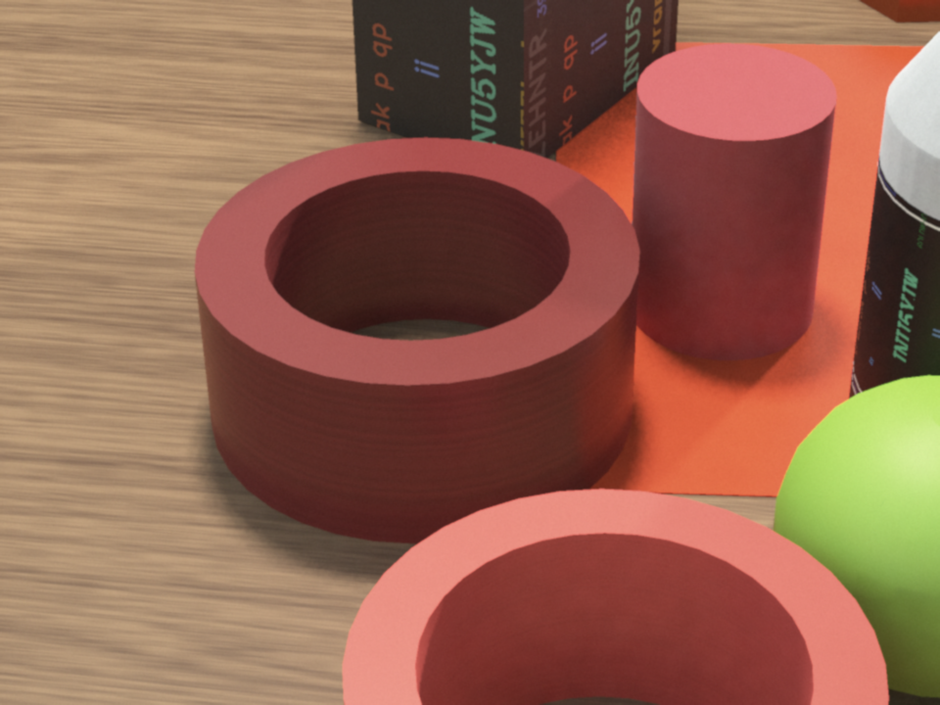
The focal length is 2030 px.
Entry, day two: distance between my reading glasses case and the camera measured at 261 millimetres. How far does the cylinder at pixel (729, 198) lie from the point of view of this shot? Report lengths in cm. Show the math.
Actual size ~ 5.0 cm
Edges: (632, 196), (824, 208)
Size in pixels = sqrt((824 - 632)**2 + (208 - 196)**2) = 192 px
Distance = focal length * actual size / size in pixels = 2030 * 5.0 / 192 = 52.9 cm
